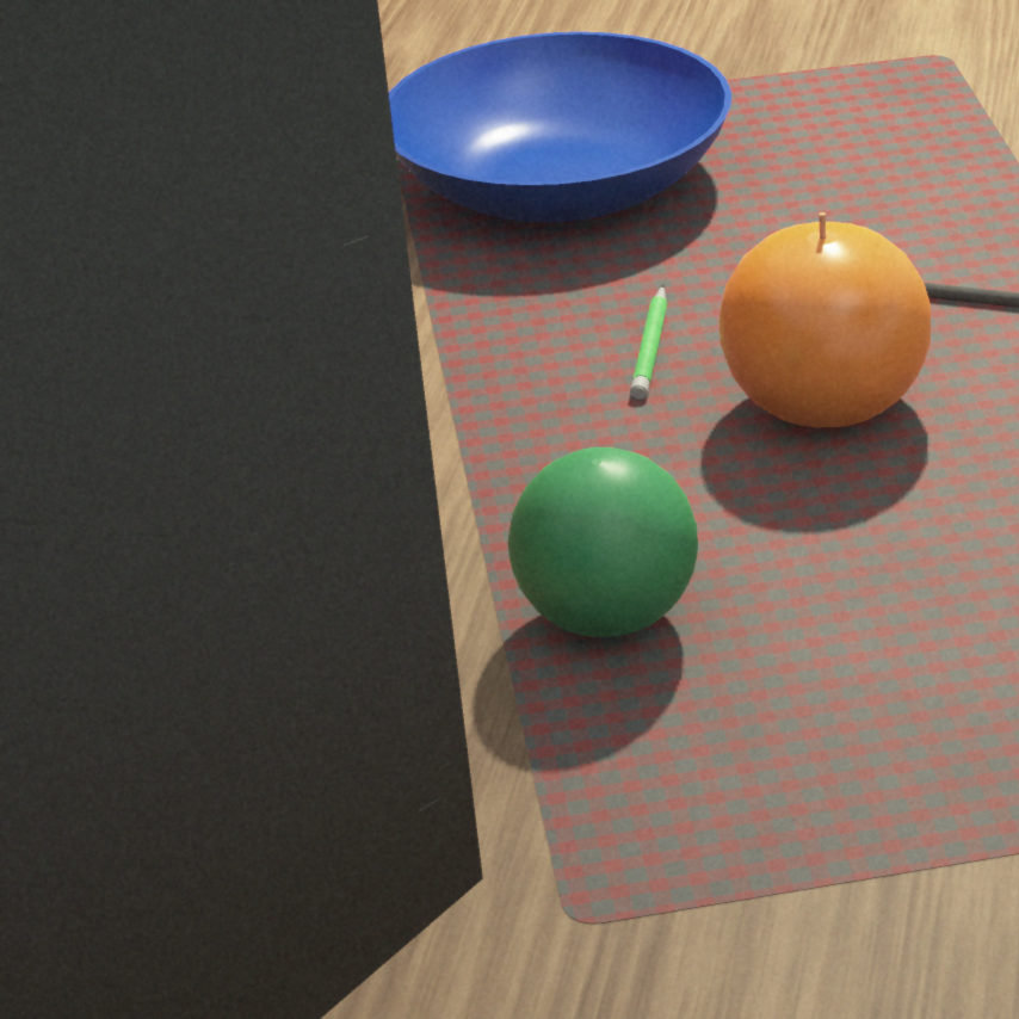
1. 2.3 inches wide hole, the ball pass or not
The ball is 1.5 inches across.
yes
